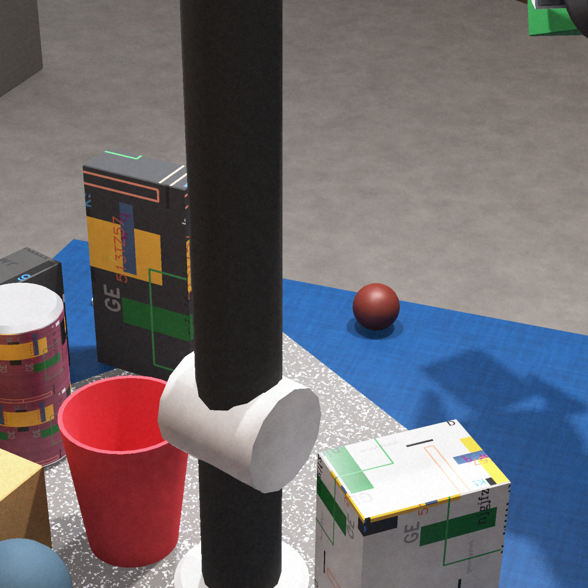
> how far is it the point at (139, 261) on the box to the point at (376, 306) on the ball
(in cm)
Roughly 21.1 cm
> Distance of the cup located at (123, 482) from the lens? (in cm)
Roughly 81.1 cm
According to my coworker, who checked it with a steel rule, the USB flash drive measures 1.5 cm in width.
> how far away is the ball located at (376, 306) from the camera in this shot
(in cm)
Roughly 109.3 cm
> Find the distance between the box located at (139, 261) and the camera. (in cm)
Roughly 99.7 cm
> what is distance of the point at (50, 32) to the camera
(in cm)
Roughly 378.2 cm
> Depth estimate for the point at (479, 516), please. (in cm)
Roughly 68.5 cm
